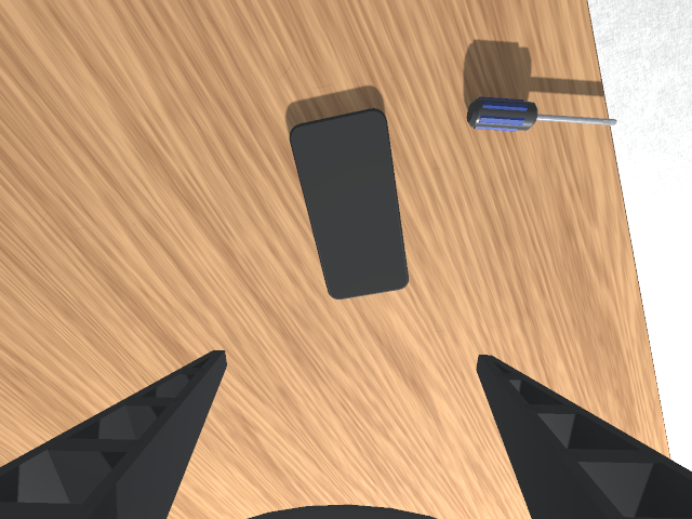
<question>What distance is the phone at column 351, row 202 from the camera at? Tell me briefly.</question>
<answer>27.9 cm from the camera.</answer>
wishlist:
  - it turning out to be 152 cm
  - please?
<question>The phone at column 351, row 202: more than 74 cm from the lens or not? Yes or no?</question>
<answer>No</answer>
